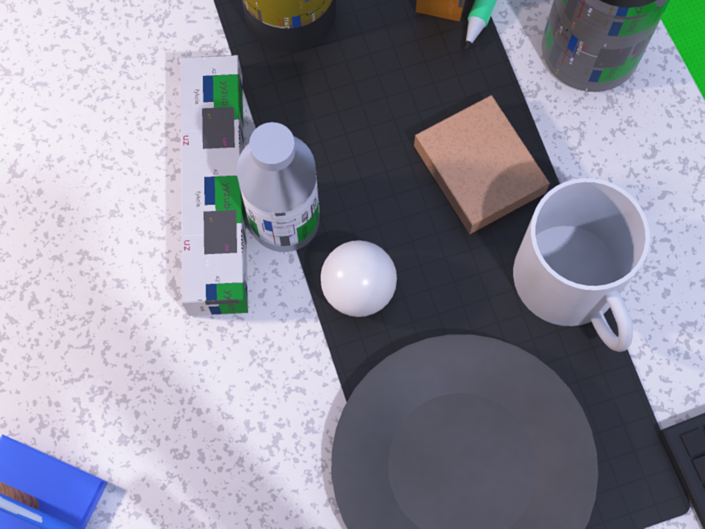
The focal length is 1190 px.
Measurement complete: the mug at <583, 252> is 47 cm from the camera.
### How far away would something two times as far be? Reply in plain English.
That would be 94 cm.

